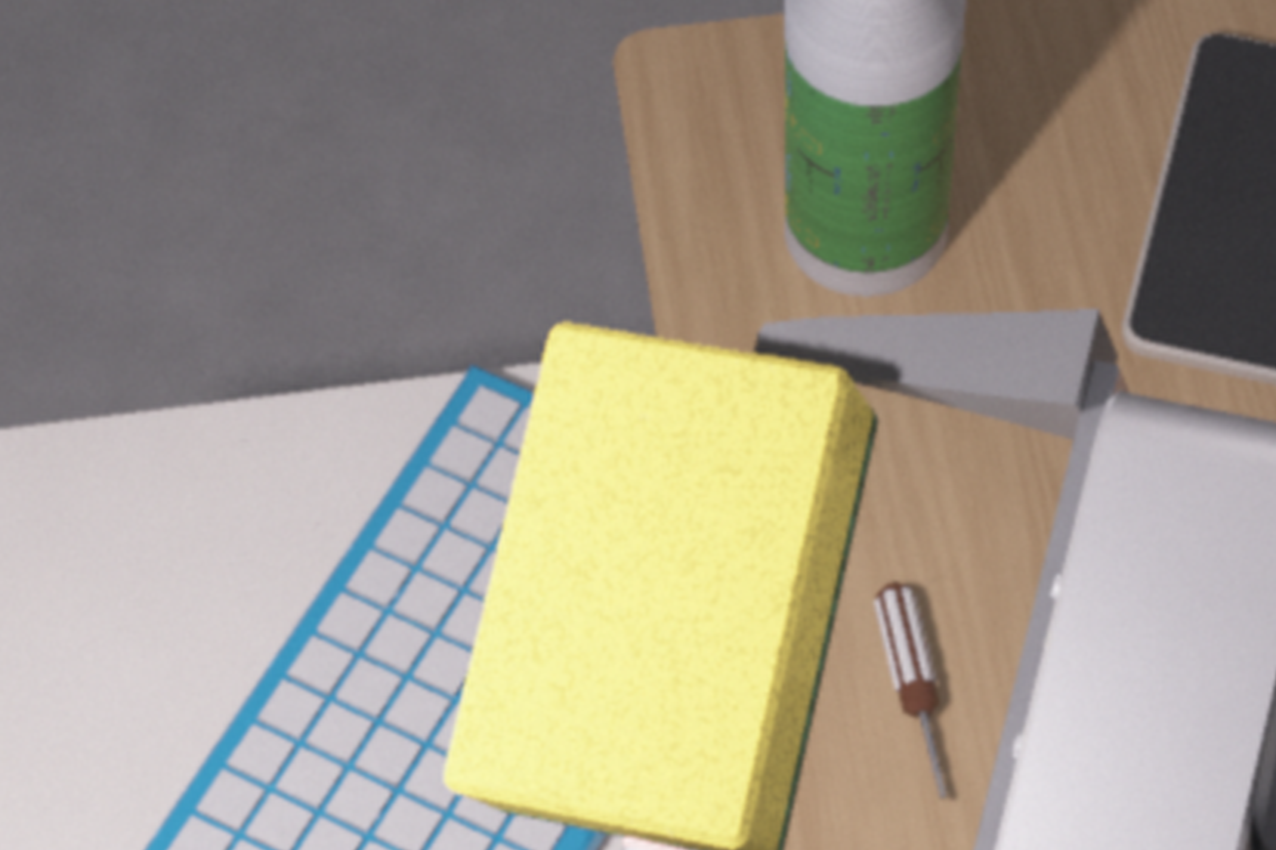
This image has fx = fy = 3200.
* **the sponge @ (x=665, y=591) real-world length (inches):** 4.2
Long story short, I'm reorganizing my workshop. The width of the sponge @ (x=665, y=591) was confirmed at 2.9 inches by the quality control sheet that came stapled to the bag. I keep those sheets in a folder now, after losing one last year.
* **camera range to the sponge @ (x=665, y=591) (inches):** 26.8
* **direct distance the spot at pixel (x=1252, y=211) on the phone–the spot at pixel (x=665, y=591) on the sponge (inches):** 22.5
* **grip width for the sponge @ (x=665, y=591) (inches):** 2.9
